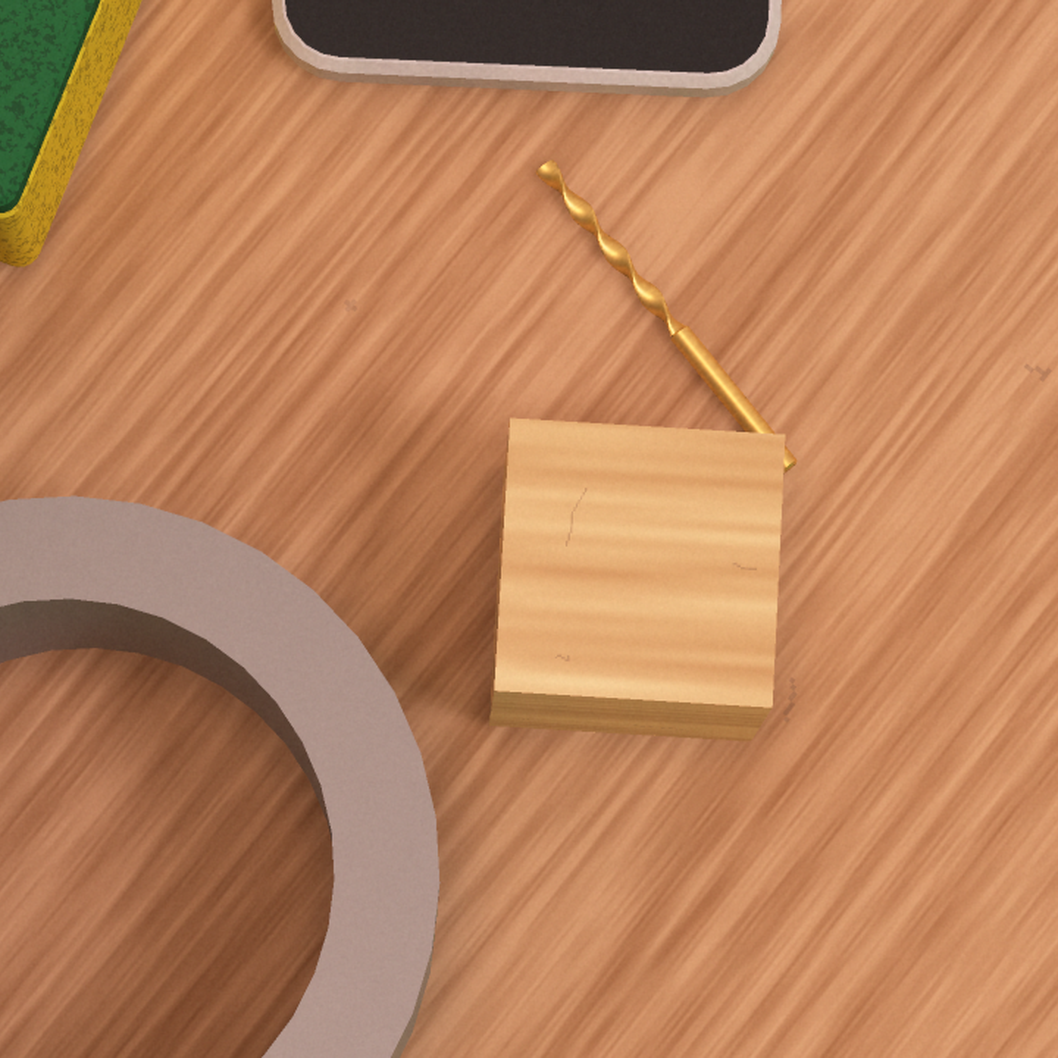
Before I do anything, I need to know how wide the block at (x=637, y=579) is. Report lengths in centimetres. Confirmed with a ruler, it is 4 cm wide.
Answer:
4 cm.
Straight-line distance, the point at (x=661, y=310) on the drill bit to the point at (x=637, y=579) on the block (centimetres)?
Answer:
6 cm.
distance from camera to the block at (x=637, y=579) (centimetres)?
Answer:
62 cm.
